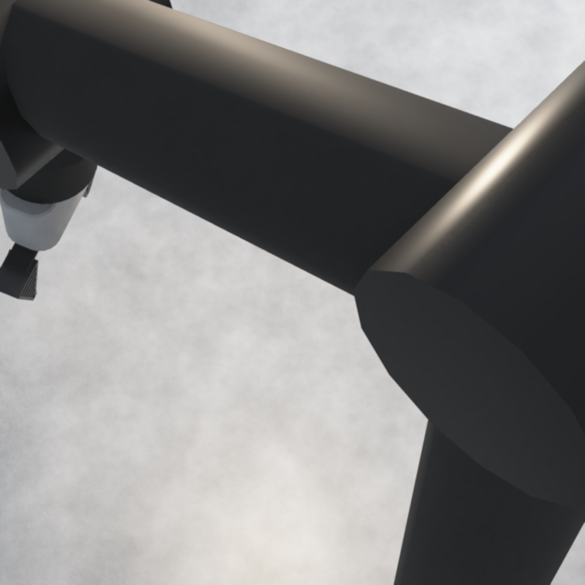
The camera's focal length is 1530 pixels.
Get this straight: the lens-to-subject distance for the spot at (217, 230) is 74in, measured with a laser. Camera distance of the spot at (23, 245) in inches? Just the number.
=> 49.2
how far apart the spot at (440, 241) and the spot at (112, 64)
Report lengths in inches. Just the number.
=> 12.7
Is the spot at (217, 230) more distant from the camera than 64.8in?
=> Yes
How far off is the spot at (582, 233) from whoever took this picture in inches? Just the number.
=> 24.8
